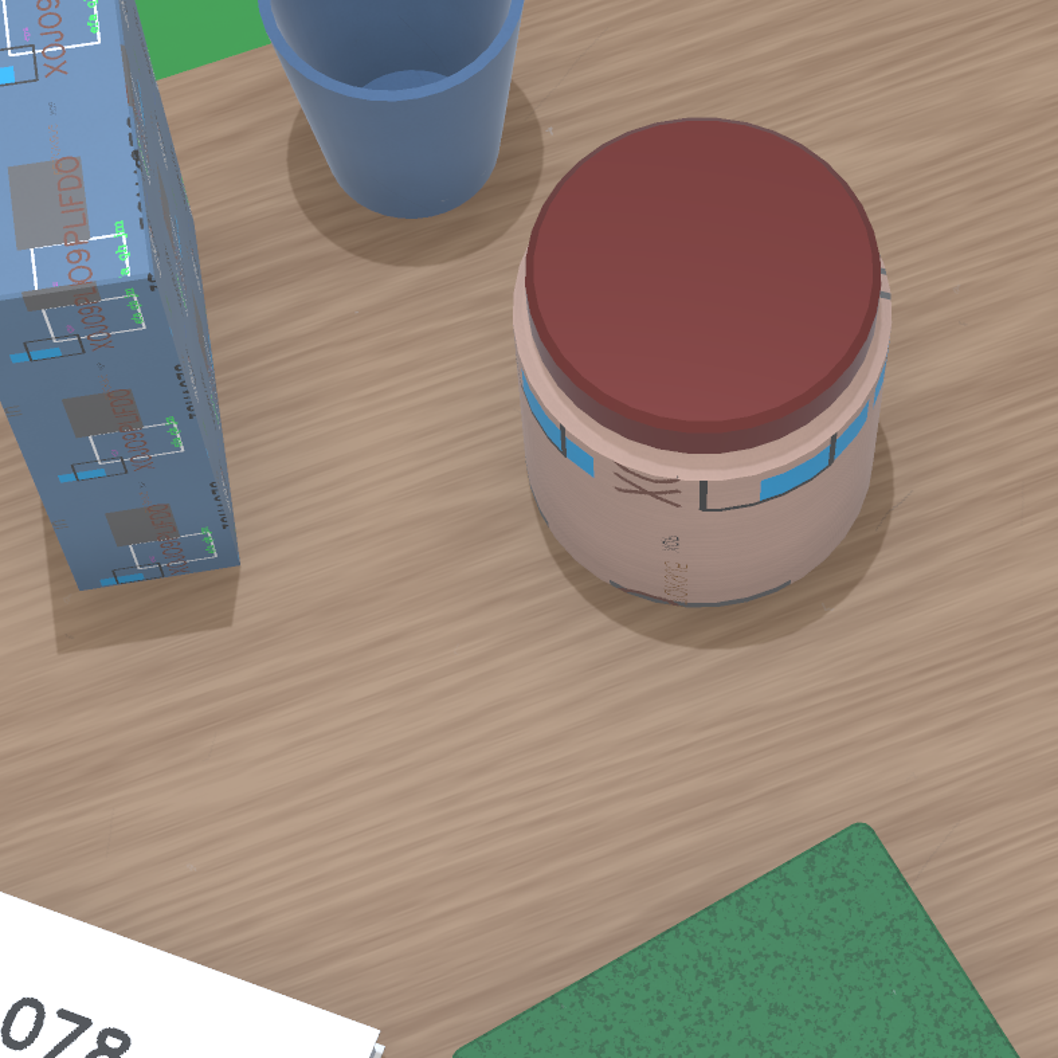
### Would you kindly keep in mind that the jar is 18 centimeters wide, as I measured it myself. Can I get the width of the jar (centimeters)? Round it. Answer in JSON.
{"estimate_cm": 18}

